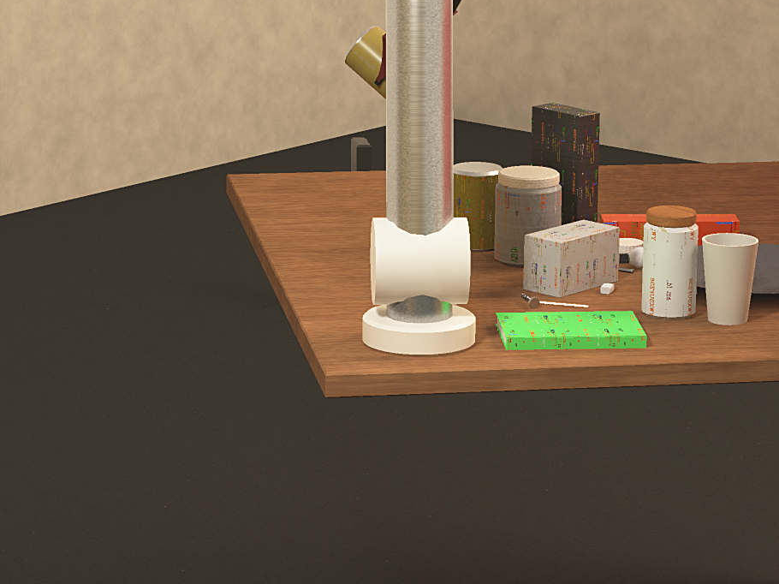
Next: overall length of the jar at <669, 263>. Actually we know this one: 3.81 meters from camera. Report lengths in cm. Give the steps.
Depth = 381.0 cm (as stated)
Edge pixels: (668, 320), (671, 206)
Apparent size = sqrt((671 - 668)^2 + (320 - 206)^2) = 114 px
Focal length: about 3400 px
Real size = depth * apparent size / focal length = 381.0 * 114 / 3400 = 12.8 cm
